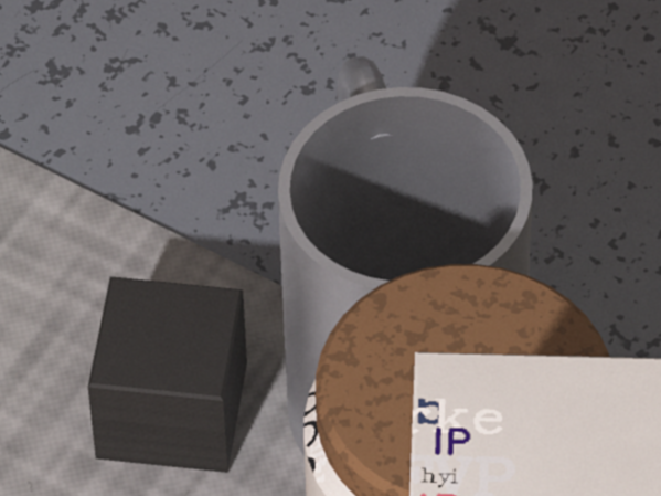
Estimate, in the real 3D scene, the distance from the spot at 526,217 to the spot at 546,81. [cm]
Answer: The direct distance between the spot at 526,217 and the spot at 546,81 works out to 16.3 cm.
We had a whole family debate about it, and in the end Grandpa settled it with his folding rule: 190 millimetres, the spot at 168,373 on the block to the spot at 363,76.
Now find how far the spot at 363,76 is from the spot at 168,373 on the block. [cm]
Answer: Straight-line distance, the spot at 168,373 on the block to the spot at 363,76: 19 cm.
